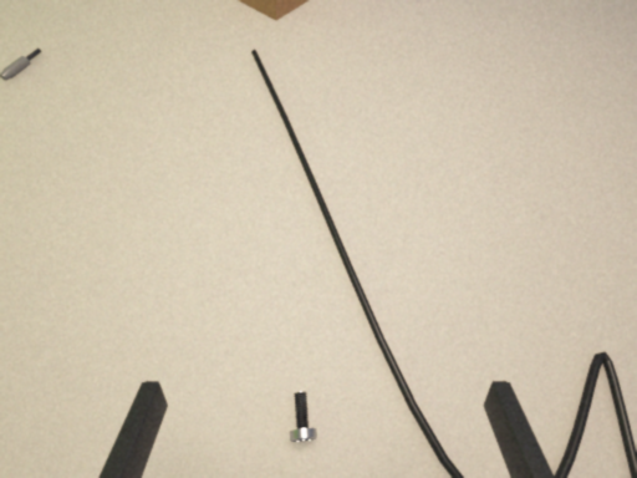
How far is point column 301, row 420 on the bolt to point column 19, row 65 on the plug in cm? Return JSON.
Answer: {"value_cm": 38.6}
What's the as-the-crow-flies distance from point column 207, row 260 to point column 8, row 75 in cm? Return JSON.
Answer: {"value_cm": 26}
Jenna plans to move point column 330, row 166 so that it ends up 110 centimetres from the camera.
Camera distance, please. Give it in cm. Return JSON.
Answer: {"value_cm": 32.9}
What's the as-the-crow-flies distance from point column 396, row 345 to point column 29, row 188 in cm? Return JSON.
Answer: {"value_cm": 29}
